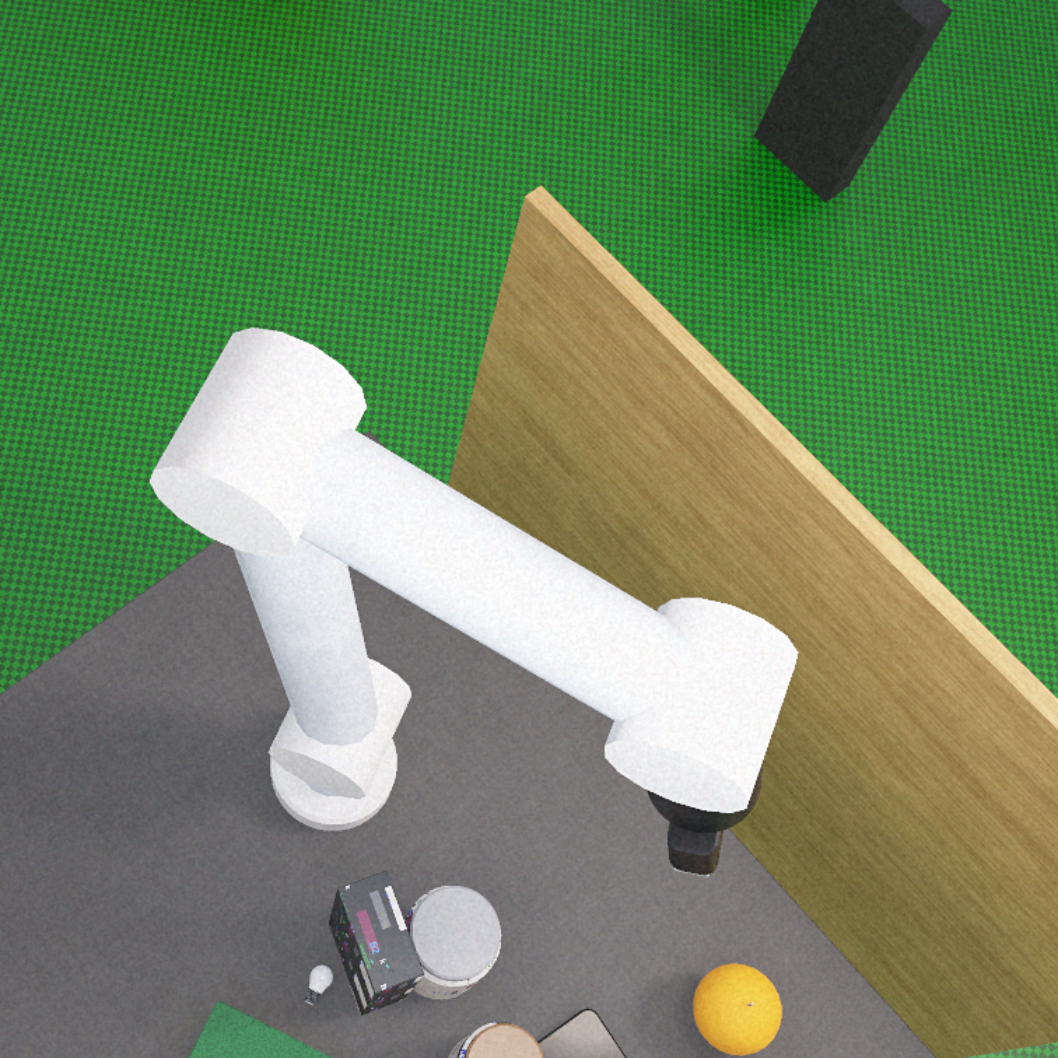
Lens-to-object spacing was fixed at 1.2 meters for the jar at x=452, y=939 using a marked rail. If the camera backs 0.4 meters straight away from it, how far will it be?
That comes to 1.6 meters.
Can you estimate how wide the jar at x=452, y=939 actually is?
0.07 meters
